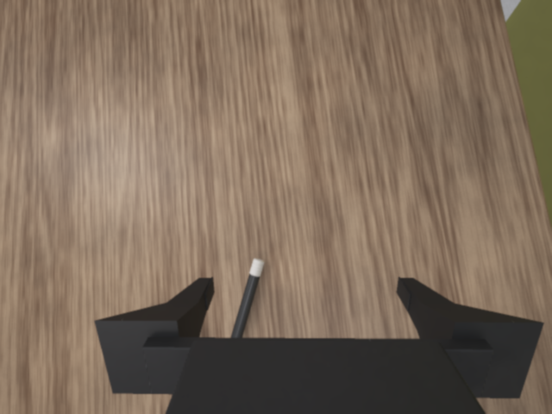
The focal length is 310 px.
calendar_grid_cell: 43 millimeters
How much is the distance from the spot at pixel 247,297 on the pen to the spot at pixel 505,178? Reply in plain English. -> 222 millimeters
